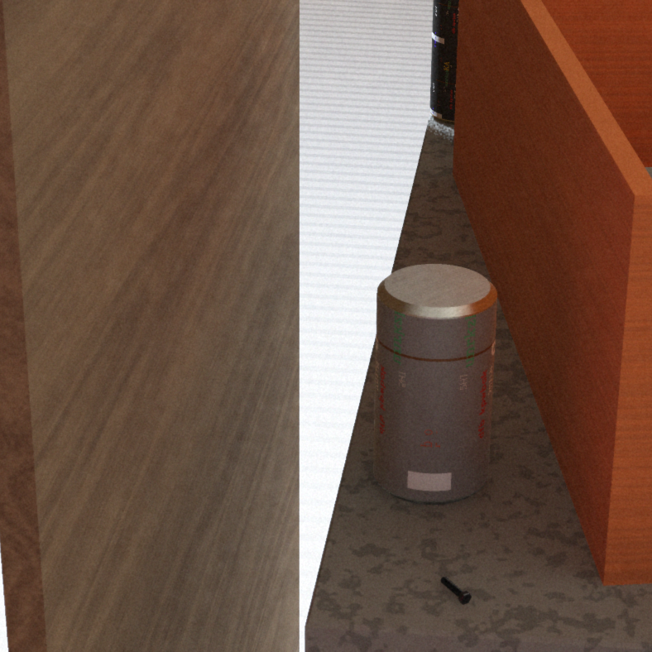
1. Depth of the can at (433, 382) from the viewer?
Depth: 1032 millimetres.
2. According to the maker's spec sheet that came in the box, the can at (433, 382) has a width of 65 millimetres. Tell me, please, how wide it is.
65 millimetres wide.
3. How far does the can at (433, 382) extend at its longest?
134 millimetres.
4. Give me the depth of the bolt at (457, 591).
It's 991 millimetres away.
